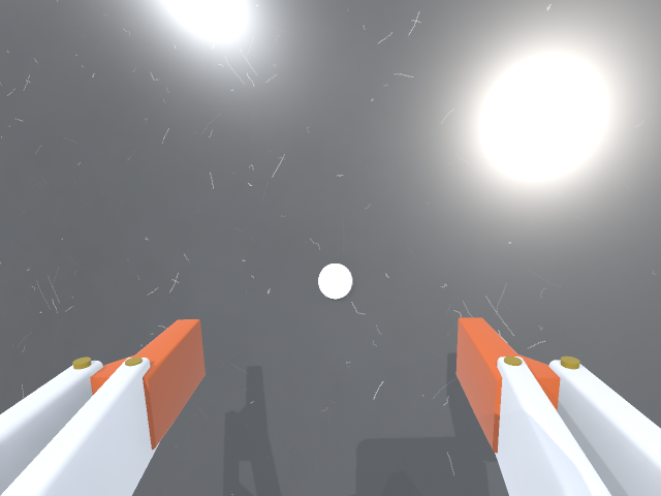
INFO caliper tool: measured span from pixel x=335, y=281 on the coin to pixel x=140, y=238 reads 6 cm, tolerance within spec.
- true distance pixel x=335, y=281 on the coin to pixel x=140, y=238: 6 cm
